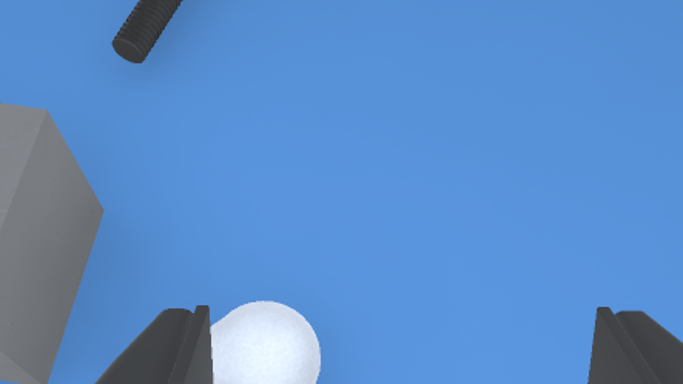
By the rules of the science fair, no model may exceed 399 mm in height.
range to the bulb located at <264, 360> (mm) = 163
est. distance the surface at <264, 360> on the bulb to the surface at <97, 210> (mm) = 66
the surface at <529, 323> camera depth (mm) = 192
